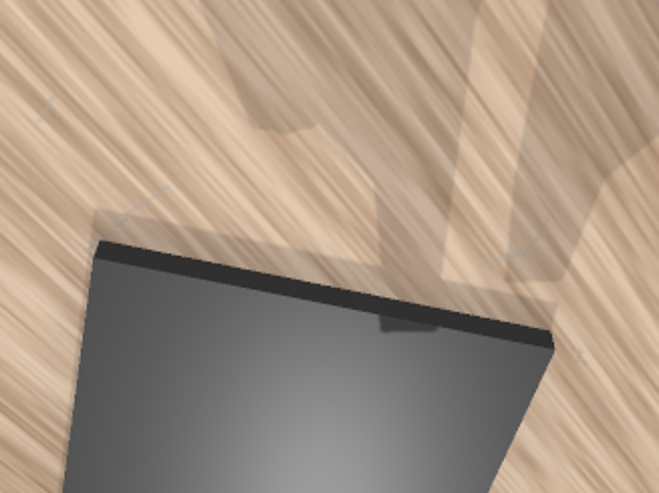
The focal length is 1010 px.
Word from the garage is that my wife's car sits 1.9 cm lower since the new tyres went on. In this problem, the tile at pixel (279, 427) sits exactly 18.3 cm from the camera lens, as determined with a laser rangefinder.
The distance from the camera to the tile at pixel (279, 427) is 18.3 cm.
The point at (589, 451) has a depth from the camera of 19.2 cm.
